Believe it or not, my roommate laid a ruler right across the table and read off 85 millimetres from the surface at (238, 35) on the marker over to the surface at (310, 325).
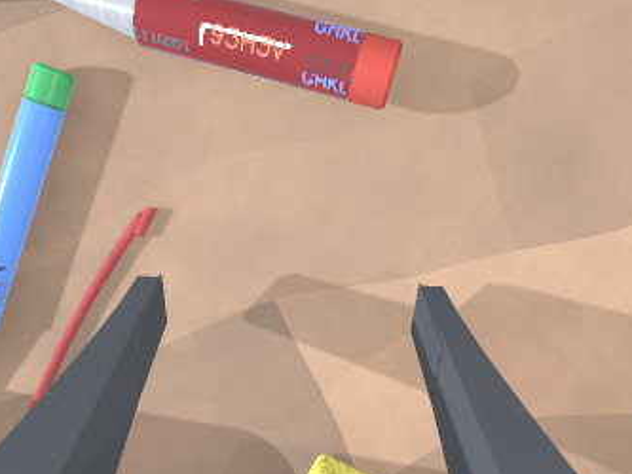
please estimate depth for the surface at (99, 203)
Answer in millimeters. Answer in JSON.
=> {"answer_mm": 162}
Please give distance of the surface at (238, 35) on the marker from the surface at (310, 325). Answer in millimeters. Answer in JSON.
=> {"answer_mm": 85}
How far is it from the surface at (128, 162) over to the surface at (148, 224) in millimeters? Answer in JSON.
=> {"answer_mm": 21}
